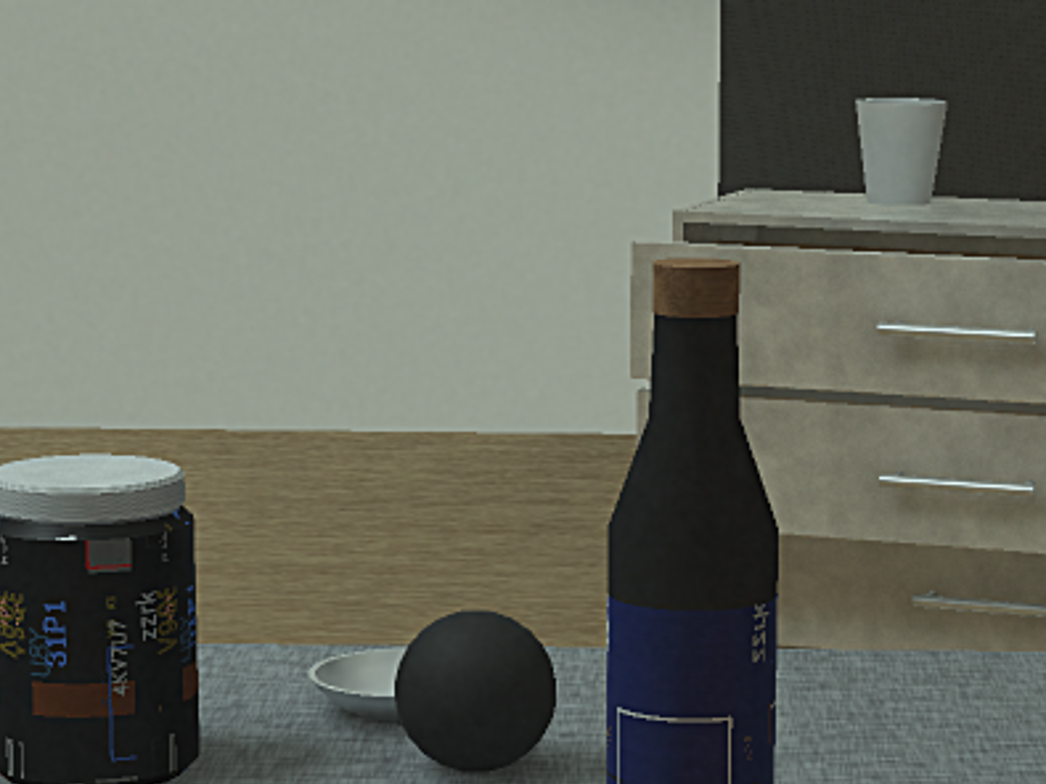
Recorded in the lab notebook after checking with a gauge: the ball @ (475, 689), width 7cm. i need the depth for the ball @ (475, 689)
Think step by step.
Physical span = 7.0 cm (as stated)
Edge pixels: (419, 747), (533, 633)
Span in pixels = √((533 − 419)² + (747 − 633)²) = 161 px
Focal length ≈ 3190 px
Depth = focal length × physical span ÷ span in pixels = 3190 × 7.0 ÷ 161 = 138.7 cm
